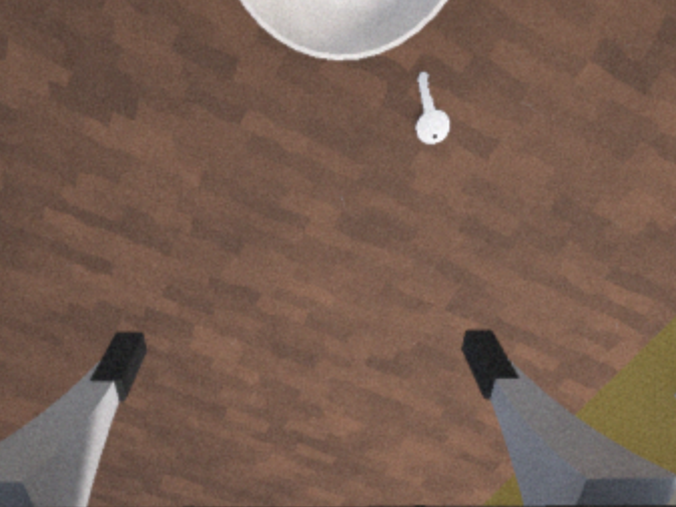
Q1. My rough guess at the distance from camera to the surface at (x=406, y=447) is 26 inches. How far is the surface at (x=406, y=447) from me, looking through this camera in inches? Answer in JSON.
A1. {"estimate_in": 21.4}

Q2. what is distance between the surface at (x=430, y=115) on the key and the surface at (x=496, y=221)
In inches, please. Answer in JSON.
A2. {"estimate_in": 4.3}

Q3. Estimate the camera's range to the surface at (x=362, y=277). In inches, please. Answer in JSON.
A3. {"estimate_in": 17.6}

